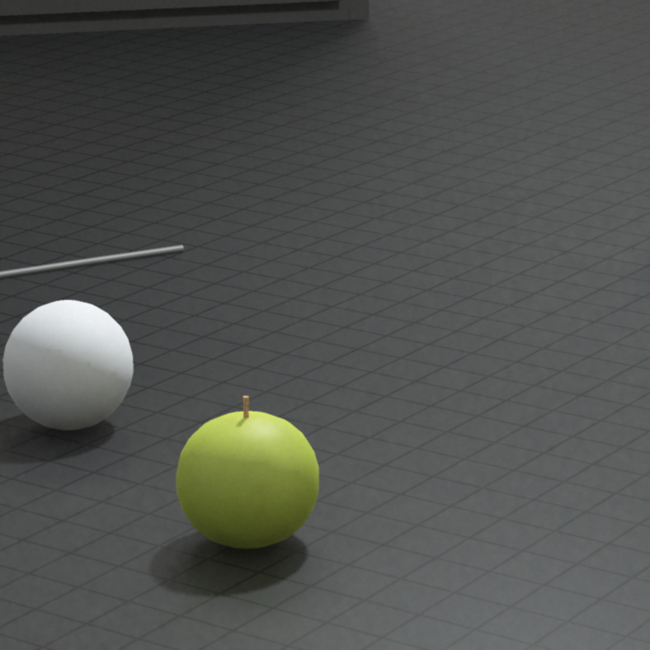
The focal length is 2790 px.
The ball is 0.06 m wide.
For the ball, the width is 0.06 m.
